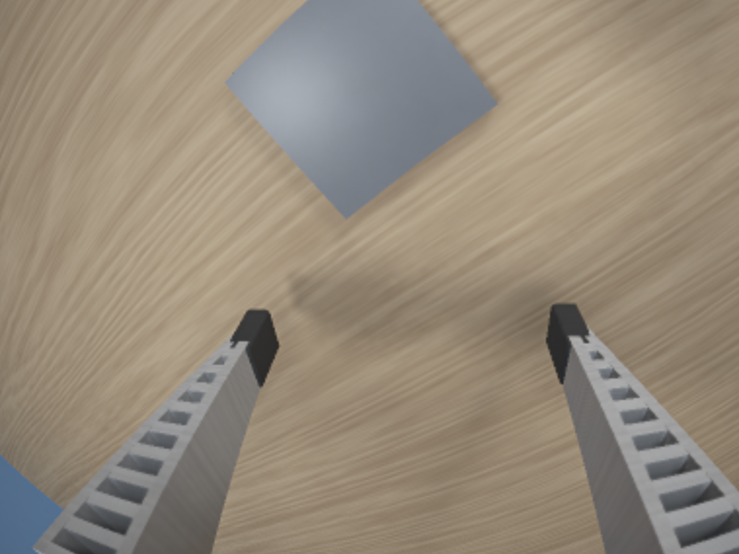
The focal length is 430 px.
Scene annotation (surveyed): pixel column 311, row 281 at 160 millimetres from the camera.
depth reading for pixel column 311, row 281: 160 millimetres
